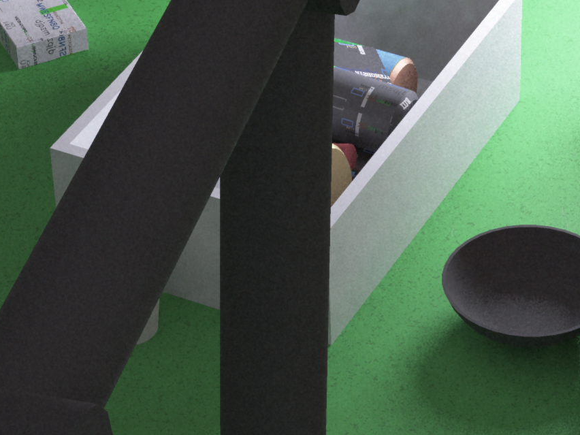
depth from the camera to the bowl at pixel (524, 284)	2.46 metres
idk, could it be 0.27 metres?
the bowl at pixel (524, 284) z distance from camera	2.46 metres
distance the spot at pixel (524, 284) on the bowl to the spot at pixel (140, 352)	0.33 metres
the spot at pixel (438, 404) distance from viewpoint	2.35 metres
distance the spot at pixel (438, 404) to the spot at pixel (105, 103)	0.39 metres
